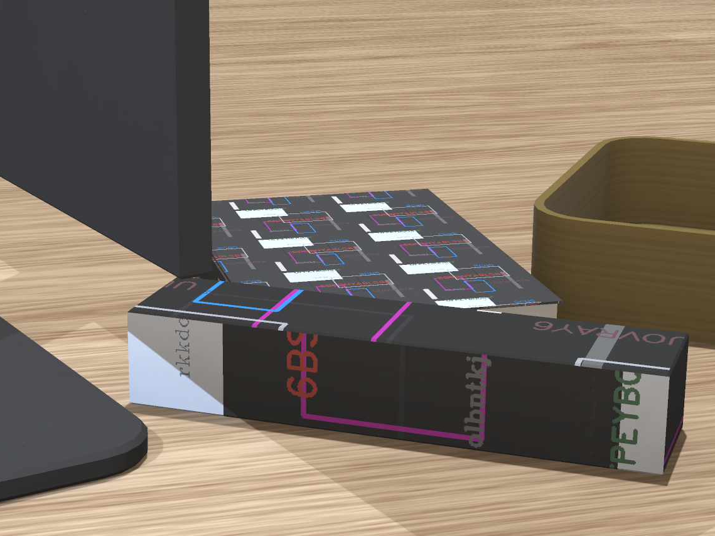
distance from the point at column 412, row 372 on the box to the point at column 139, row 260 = 0.252m
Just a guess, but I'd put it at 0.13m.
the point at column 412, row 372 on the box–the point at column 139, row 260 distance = 0.252m
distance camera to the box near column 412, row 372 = 0.636m
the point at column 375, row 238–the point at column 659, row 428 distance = 0.239m
